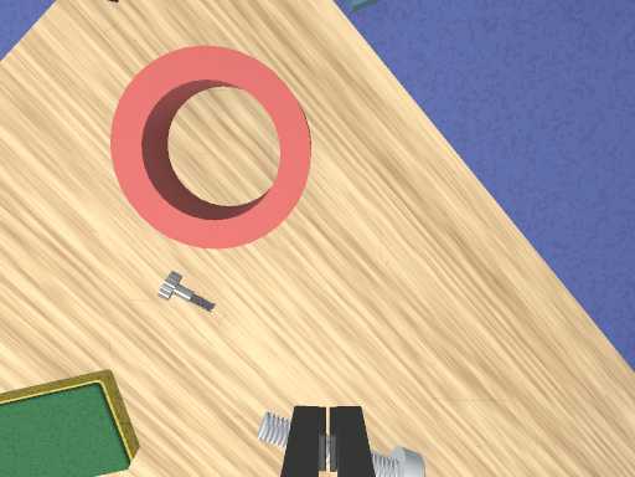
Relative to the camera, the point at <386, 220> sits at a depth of 319 mm.
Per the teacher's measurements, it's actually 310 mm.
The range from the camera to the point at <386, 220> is 310 mm.
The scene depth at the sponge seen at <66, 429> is 317 mm.
